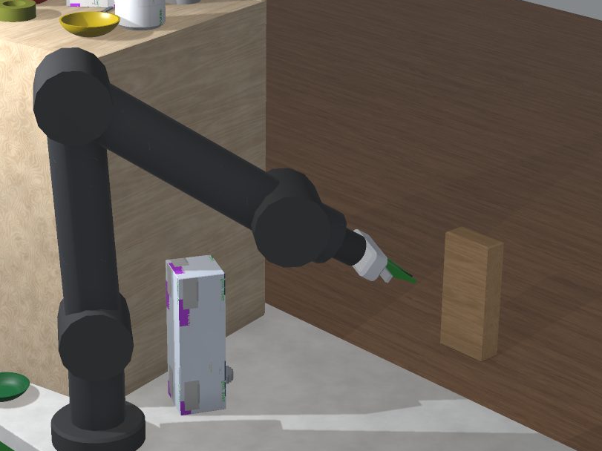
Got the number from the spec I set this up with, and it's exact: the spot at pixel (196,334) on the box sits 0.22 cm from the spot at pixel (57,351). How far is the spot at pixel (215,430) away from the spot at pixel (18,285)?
Around 0.35 m
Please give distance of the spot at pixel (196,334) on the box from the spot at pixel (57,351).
Roughly 0.22 m. The 0.22 cm figure must have the wrong number or unit.
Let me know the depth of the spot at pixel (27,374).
Around 2.47 m
